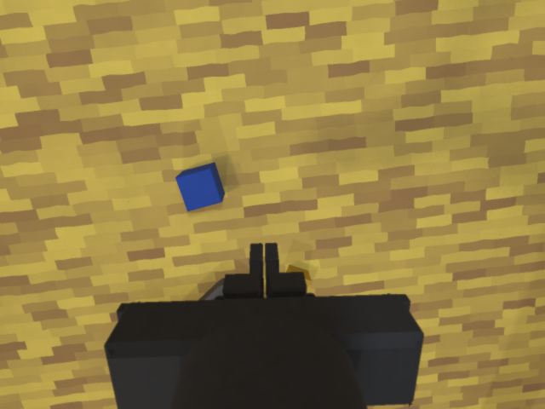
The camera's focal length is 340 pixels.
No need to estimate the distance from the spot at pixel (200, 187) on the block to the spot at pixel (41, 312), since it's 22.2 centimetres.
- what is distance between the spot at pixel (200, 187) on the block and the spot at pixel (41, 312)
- 22.2 centimetres
